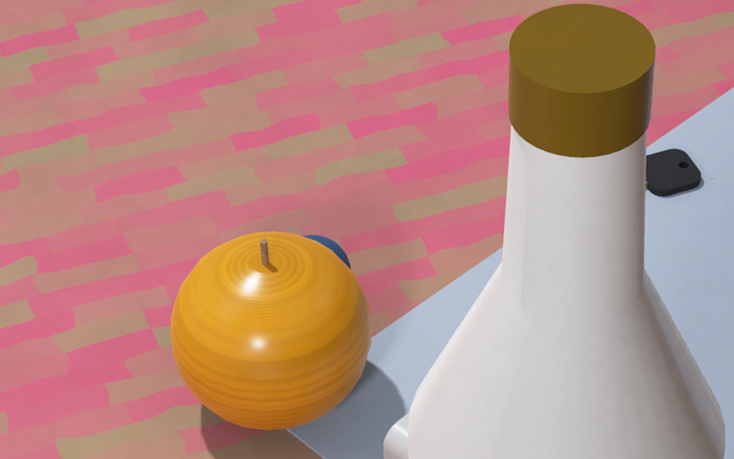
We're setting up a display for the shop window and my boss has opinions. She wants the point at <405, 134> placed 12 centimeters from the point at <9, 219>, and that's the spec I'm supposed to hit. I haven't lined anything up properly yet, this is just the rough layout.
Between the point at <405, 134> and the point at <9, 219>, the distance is 16 centimeters.
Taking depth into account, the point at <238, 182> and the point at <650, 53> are 45 centimeters apart.
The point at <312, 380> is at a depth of 75 centimeters.
